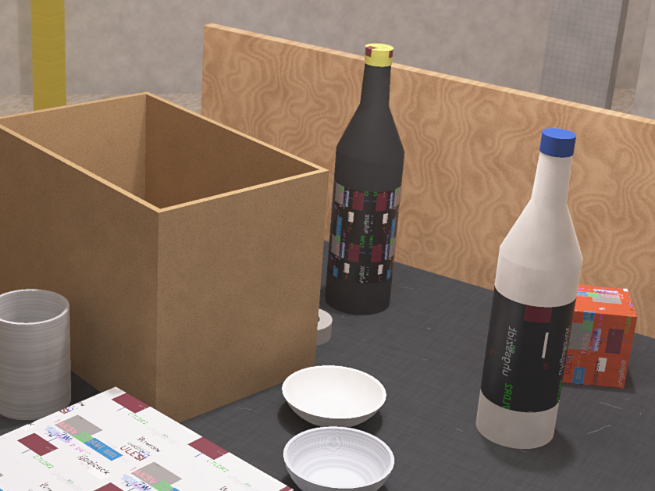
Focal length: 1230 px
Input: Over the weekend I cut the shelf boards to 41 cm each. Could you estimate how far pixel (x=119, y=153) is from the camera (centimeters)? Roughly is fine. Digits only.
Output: 138
